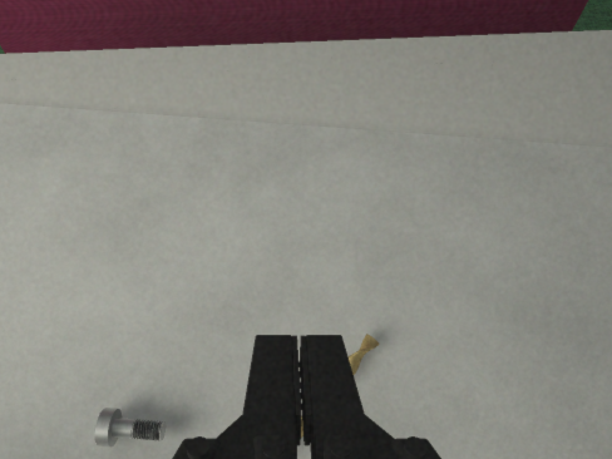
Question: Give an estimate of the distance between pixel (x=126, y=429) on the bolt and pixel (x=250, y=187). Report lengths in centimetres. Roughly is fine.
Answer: 14

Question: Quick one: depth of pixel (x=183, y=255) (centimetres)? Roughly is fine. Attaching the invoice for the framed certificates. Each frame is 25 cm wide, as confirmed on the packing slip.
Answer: 26

